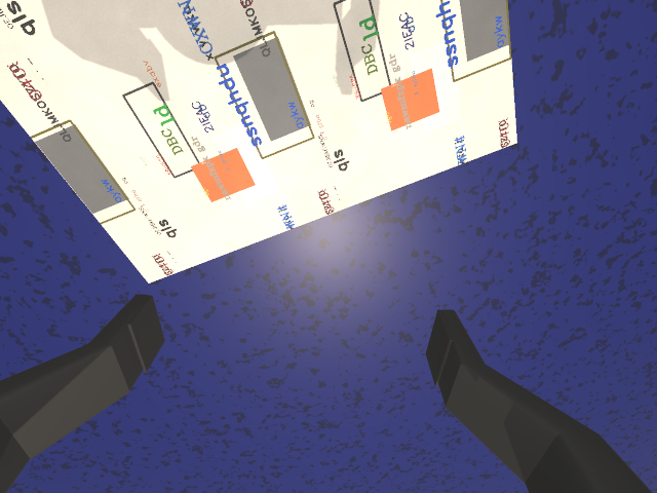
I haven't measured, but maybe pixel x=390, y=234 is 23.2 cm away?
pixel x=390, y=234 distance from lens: 26.5 cm.
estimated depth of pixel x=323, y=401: 35.5 cm.
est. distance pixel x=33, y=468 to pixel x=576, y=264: 58.8 cm.
